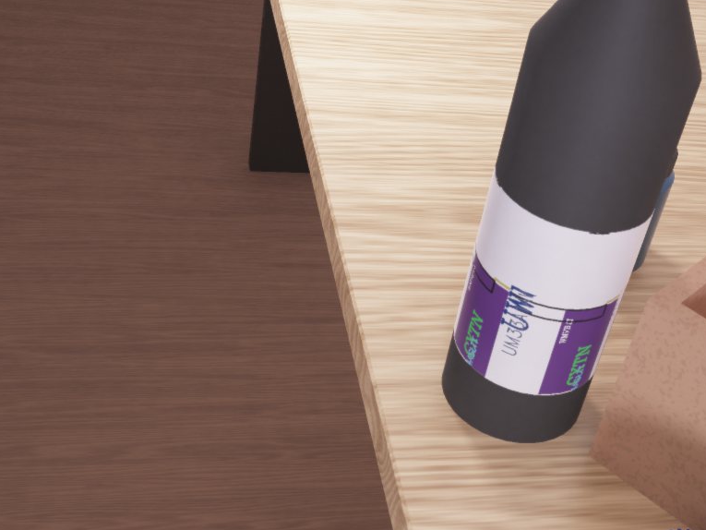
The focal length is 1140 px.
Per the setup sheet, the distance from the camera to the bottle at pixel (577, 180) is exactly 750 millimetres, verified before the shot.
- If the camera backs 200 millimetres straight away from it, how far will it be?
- 950 millimetres.
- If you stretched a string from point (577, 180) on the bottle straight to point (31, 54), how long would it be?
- 3373 millimetres.
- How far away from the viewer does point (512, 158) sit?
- 781 millimetres.
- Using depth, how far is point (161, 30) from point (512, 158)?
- 3493 millimetres.
